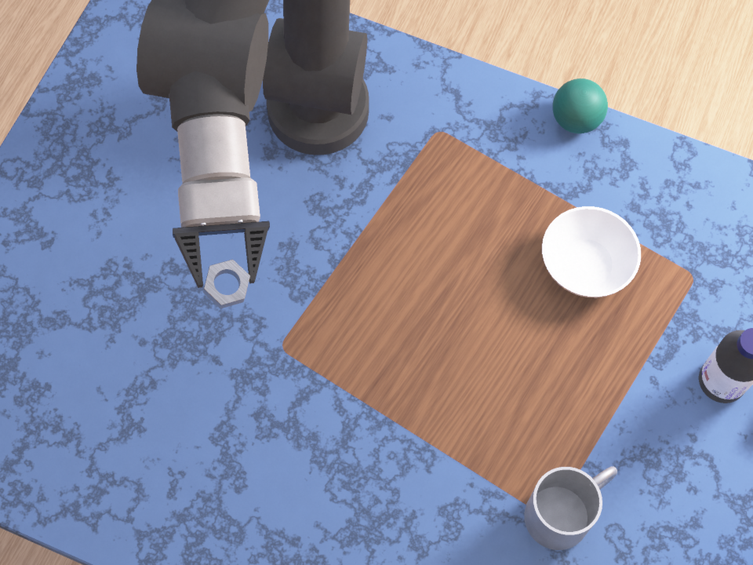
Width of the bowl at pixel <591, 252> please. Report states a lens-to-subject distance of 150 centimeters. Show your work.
Depth ~ 150.0 cm (given)
Edges: (543, 251), (640, 251)
Apparent size = 640 - 543 = 97 px
Focal length ~ 1280 px
True size = depth * apparent size / focal length = 150.0 * 97 / 1280 = 11.4 cm
